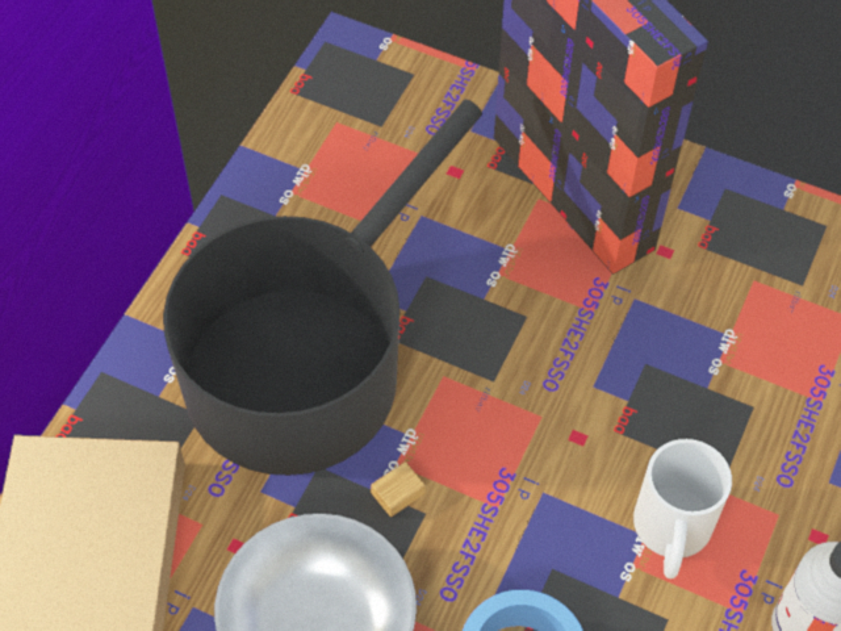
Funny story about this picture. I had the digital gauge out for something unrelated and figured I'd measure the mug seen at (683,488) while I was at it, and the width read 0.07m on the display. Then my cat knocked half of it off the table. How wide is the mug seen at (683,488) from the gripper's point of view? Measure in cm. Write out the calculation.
Physical span = 7.0 cm (as stated)
So the width is 7.0 cm.
